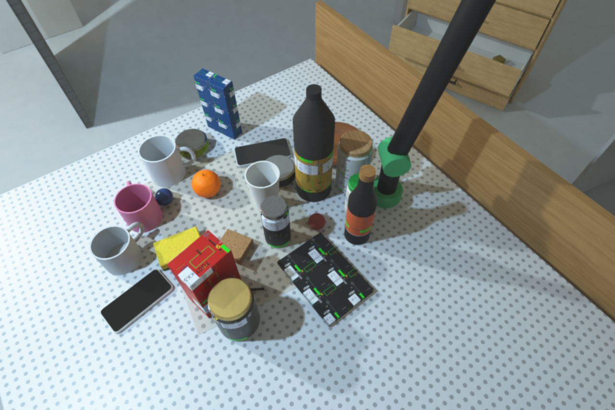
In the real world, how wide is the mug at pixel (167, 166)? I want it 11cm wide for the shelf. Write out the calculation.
Distance from the camera ≈ 102.2 cm
Opposite edges: (140, 144), (184, 174)
Size in the image = √((184 - 140)² + (174 - 144)²) = 53 px
Focal length ≈ 410 px
Physical size = distance from the camera · size in the image / focal length = 102.2 · 53 / 410 = 13.2 cm
